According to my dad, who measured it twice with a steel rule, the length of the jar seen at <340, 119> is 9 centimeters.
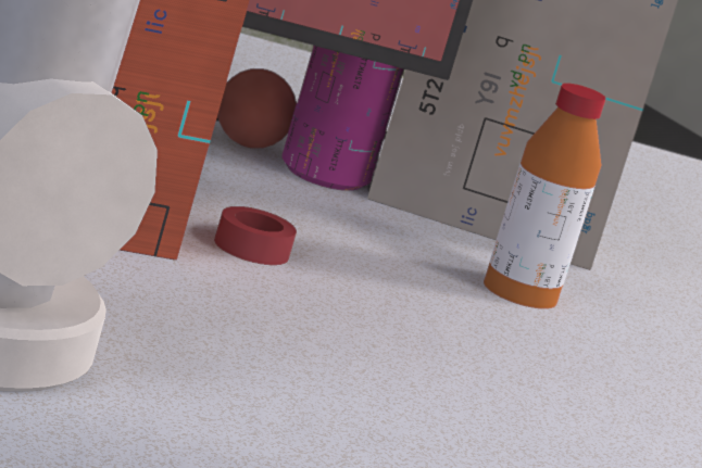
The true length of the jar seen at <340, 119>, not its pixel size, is 9 centimeters.
